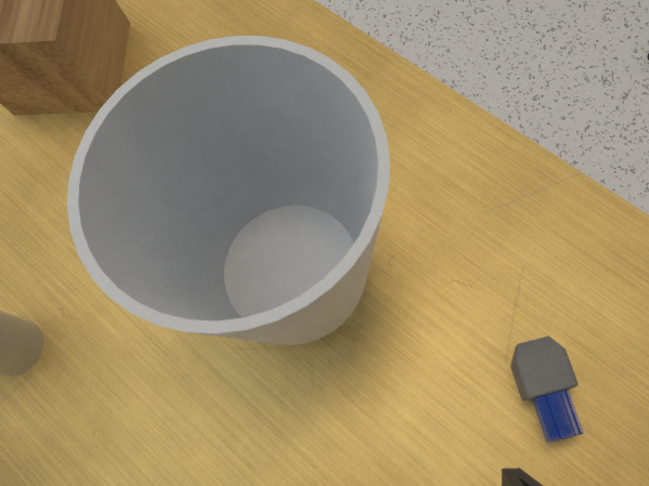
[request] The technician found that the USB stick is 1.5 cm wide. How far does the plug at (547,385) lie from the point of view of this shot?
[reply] Approx. 19.7 cm.
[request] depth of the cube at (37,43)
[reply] Approx. 23.2 cm.
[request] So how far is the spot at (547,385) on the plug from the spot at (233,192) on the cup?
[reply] Approx. 13.1 cm.
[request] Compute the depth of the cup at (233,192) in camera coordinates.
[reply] Approx. 22.4 cm.
